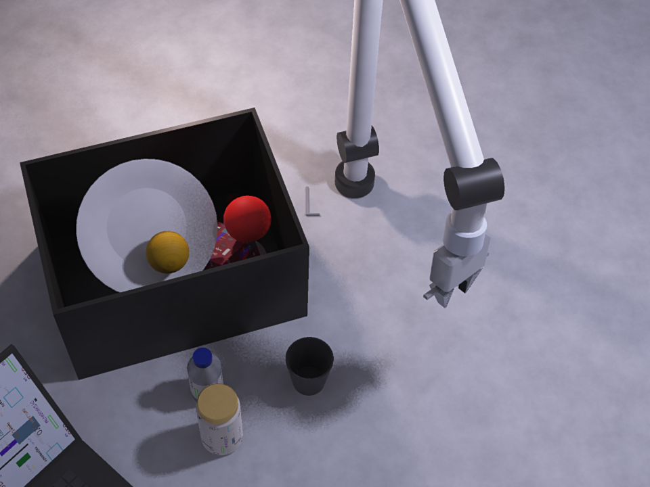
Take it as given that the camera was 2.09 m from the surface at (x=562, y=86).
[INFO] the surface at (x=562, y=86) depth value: 2.09 m
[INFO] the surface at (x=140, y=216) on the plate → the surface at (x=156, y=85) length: 0.48 m
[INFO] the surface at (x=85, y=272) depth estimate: 1.81 m
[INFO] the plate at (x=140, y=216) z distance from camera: 1.66 m
